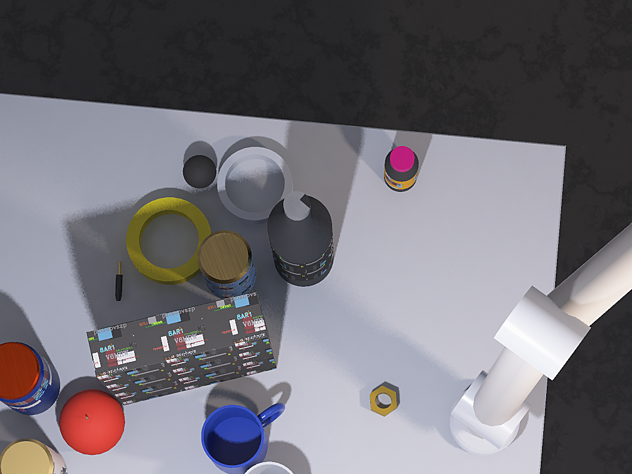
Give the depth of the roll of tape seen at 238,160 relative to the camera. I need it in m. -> 2.39 m.
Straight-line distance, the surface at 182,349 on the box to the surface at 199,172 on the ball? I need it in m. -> 0.34 m.
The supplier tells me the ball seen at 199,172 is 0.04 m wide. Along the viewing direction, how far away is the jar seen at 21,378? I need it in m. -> 2.14 m.
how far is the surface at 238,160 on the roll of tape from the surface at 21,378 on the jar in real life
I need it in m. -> 0.39 m.
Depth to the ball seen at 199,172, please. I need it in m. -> 2.29 m.
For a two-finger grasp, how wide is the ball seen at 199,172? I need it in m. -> 0.04 m.
